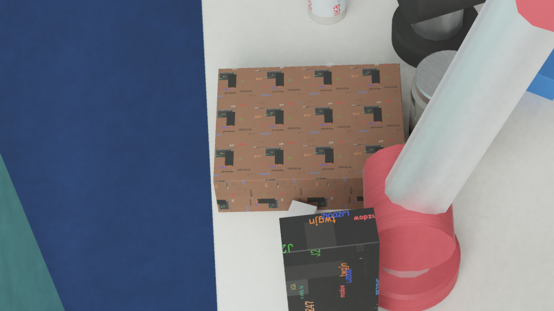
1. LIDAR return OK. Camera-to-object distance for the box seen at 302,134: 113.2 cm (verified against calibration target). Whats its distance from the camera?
The answer is 113.2 cm.
